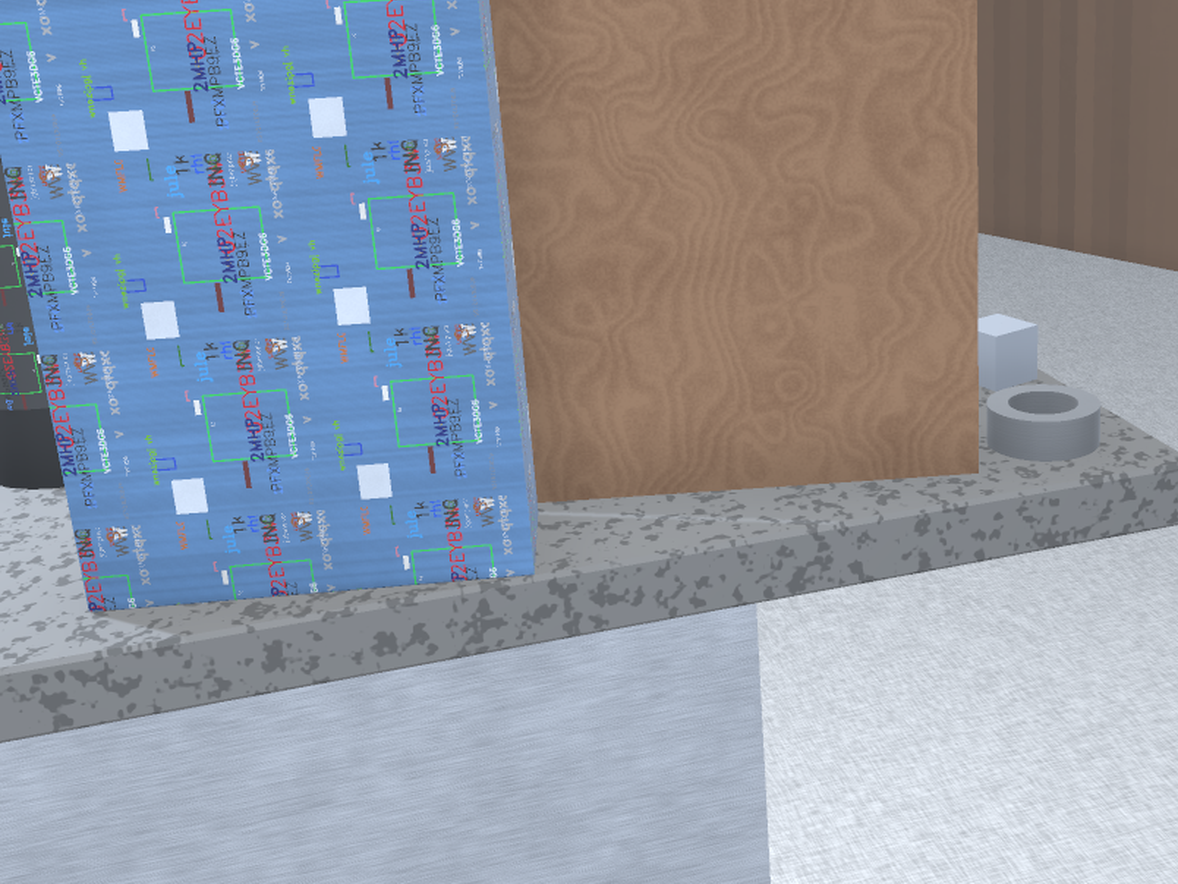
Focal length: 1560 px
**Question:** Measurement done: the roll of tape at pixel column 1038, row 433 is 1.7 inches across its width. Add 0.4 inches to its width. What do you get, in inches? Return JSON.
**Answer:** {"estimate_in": 2.1}

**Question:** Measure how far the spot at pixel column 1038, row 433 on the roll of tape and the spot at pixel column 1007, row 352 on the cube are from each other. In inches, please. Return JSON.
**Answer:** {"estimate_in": 3.5}

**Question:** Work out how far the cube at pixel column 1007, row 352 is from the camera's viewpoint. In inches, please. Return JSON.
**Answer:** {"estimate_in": 27}

